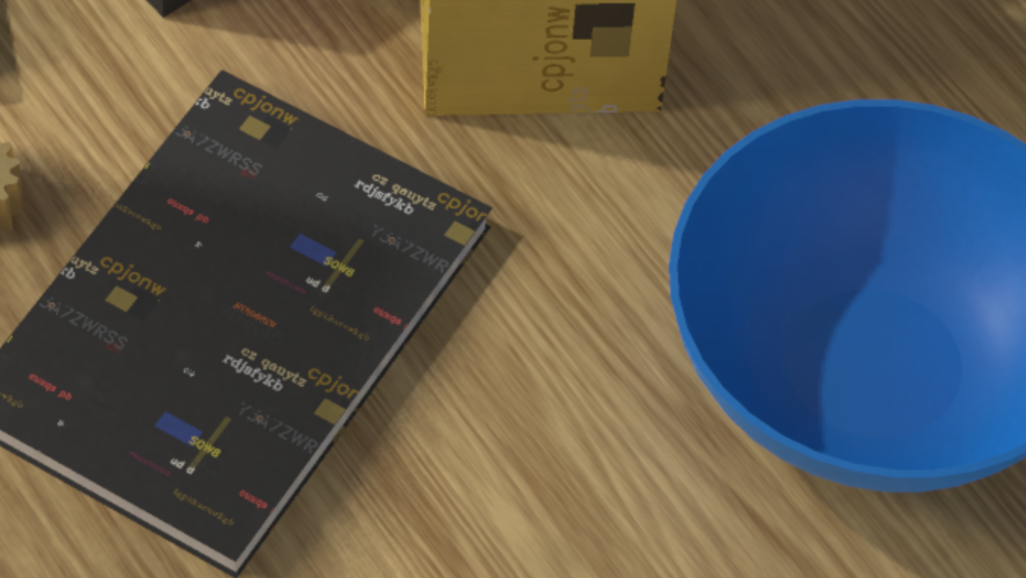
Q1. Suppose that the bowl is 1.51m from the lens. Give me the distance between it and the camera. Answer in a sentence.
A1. The z-distance from the camera to the bowl is 1.51m.

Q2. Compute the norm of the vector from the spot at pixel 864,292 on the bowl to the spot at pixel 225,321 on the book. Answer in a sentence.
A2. The direct distance between the spot at pixel 864,292 on the bowl and the spot at pixel 225,321 on the book works out to 0.27m.

